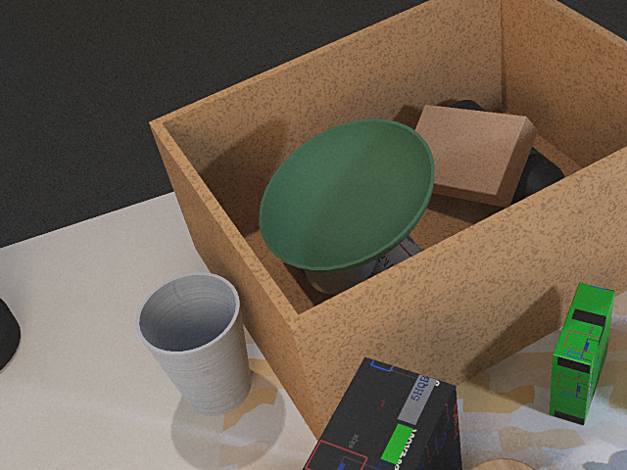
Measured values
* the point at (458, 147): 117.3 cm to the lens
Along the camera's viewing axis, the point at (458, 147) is 117.3 cm out.
